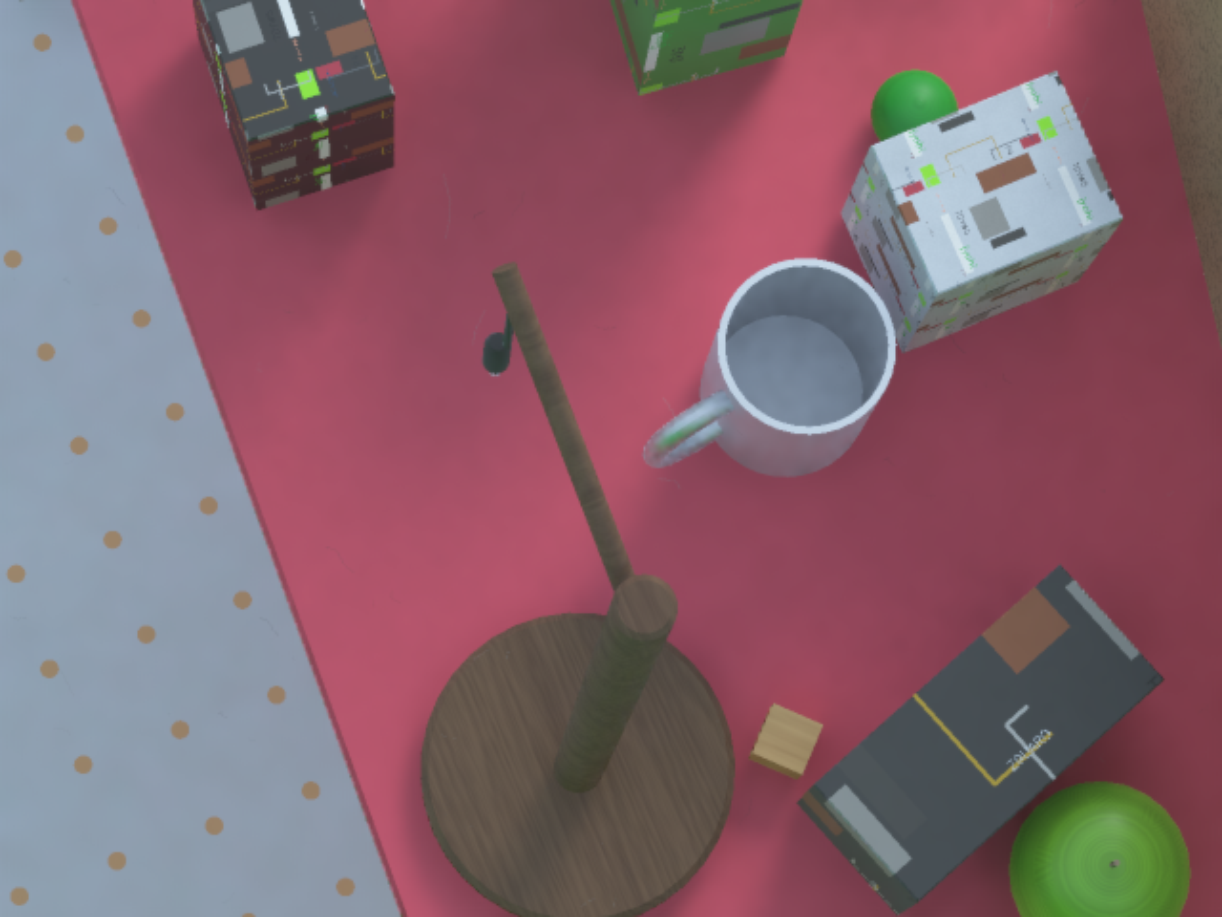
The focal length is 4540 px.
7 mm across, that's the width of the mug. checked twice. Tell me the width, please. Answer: I think there's been a mix-up: it looks like 7 cm, not 7 mm.
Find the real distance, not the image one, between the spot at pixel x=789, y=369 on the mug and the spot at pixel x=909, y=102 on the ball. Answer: 12 cm
